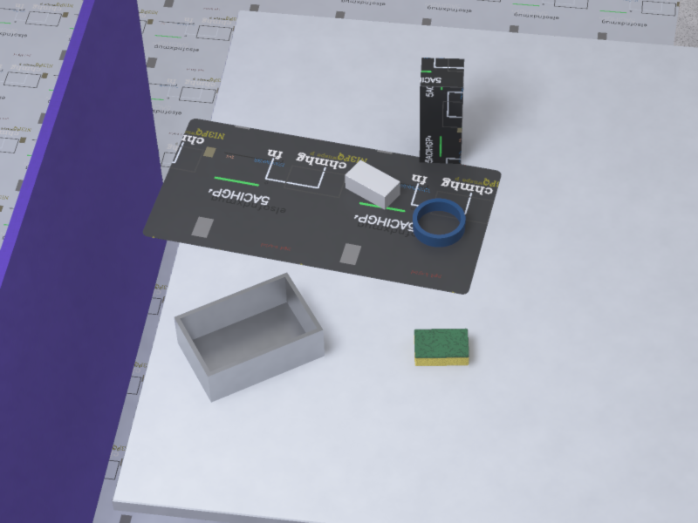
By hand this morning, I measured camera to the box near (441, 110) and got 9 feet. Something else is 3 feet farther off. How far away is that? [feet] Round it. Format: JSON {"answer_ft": 12}
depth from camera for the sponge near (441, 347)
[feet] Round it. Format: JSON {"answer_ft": 8}
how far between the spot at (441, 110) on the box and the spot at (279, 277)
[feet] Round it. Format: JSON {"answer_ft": 1}
